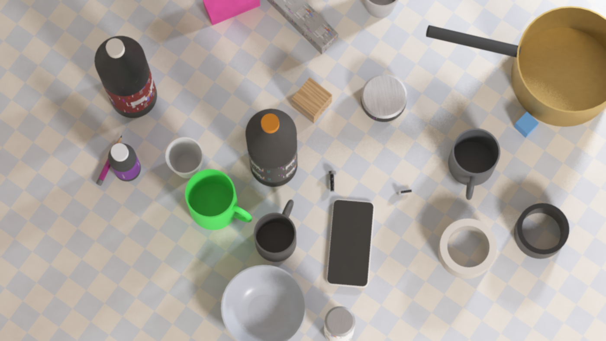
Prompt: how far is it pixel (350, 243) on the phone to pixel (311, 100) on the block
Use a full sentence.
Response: A string stretched from pixel (350, 243) on the phone to pixel (311, 100) on the block would measure 0.27 meters.

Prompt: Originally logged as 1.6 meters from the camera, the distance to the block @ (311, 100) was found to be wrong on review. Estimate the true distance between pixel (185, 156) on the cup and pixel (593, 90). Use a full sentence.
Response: Pixel (185, 156) on the cup and pixel (593, 90) are 0.77 meters apart.

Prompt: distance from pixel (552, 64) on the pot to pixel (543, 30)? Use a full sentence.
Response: The vector from pixel (552, 64) on the pot to pixel (543, 30) has a length of 0.07 meters.

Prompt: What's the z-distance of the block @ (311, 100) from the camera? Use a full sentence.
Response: The range from the camera to the block @ (311, 100) is 3.07 meters.

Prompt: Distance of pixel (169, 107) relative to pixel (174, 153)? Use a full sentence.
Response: The distance from pixel (174, 153) to pixel (169, 107) is 0.11 meters.

